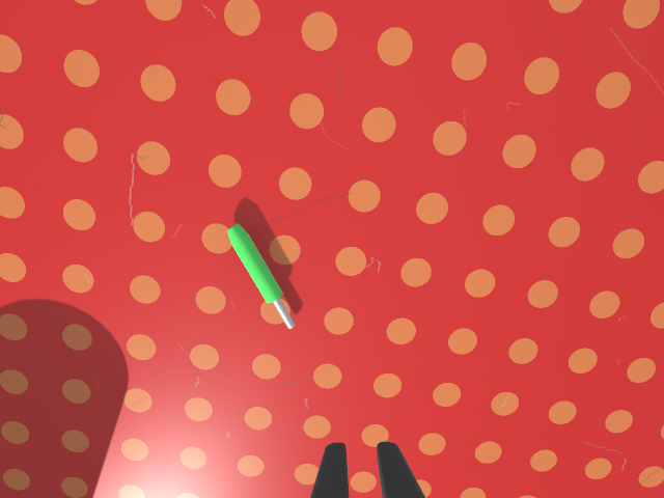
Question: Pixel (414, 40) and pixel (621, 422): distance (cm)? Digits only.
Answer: 23.3

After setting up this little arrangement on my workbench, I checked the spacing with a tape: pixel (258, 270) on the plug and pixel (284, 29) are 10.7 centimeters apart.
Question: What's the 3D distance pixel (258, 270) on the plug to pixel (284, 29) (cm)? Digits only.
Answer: 10.7

